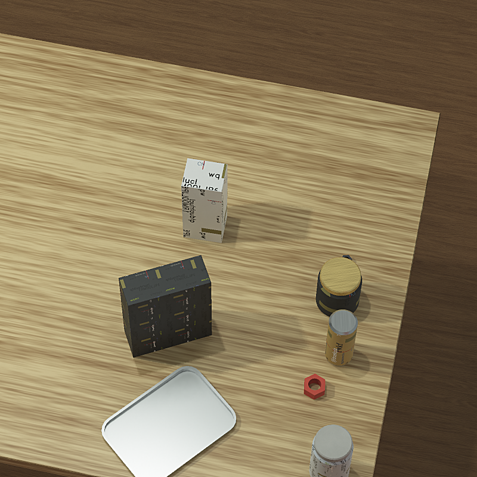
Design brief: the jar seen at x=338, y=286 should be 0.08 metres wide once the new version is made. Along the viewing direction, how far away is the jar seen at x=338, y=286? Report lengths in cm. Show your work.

Physical size ≈ 8.1 cm
Endpoints: (317, 284), (361, 289)
Apparent size = √((361 - 317)² + (289 - 284)²) = 44 px
Focal length ≈ 1630 px
Distance = focal length · physical size / apparent size = 1630 · 8.1 / 44 = 300.1 cm
